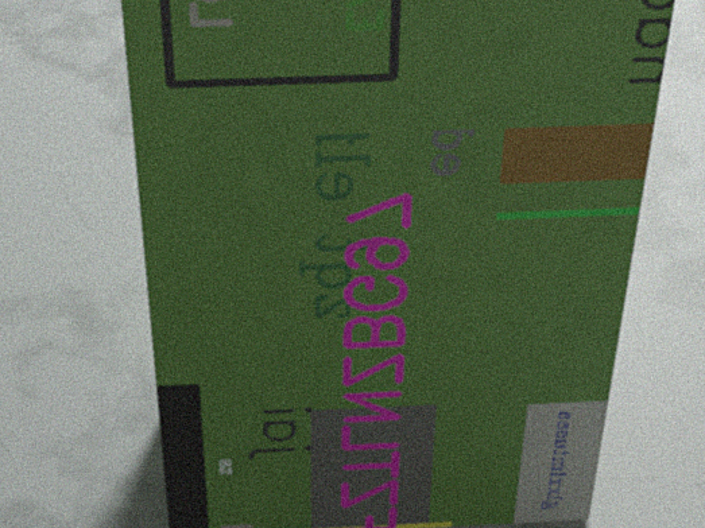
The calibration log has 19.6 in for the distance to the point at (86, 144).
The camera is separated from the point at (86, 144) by 19.6 in.
